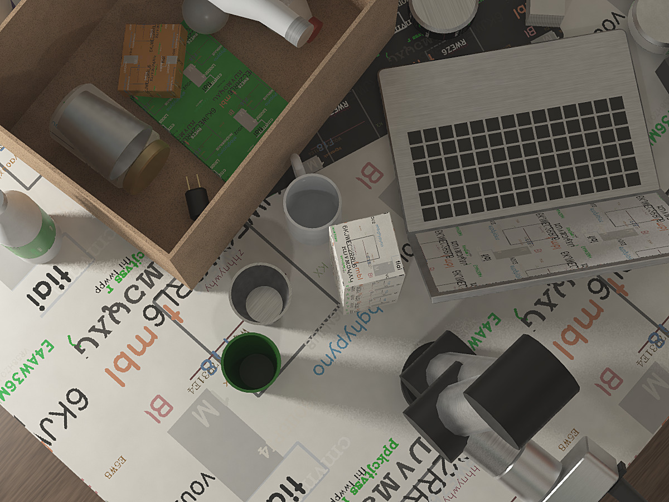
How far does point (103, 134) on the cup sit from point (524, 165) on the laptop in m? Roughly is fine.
The distance is about 0.5 m.

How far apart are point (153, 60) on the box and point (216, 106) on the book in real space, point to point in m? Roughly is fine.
Just about 0.1 m.

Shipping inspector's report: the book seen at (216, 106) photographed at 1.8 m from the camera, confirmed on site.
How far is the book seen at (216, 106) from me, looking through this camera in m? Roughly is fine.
The stated value is 1.8 m.

